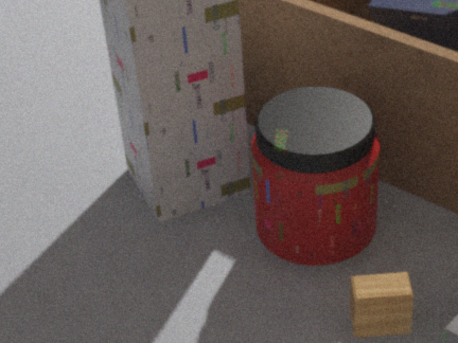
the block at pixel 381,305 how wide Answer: 3.7 cm.
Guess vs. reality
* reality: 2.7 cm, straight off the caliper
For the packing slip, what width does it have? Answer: 2.7 cm.
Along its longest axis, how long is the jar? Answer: 8.3 cm.
